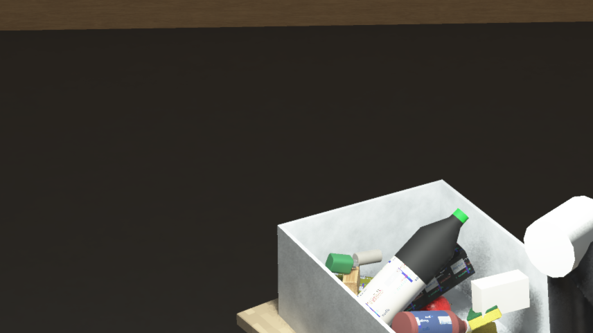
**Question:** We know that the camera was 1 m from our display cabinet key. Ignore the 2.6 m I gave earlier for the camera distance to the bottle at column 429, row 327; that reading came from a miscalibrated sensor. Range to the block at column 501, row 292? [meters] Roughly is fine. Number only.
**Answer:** 3.4

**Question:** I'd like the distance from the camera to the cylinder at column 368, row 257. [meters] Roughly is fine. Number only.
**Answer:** 3.5

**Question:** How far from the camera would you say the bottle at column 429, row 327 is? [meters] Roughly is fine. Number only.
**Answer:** 3.3

